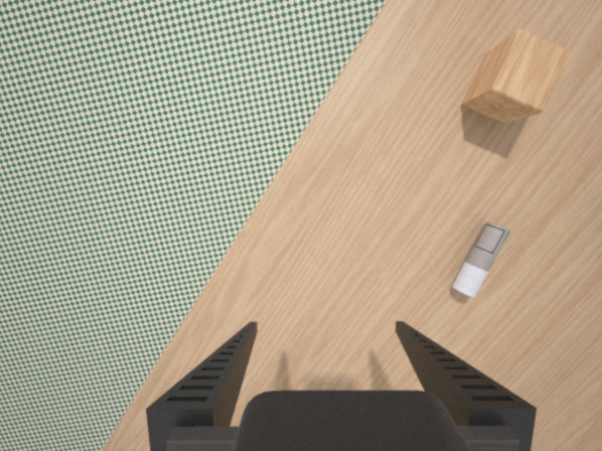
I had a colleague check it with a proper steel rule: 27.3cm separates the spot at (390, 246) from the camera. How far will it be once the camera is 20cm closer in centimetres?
7.3cm

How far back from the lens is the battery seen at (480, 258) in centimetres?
25.1cm

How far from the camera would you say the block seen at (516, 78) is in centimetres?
20.3cm

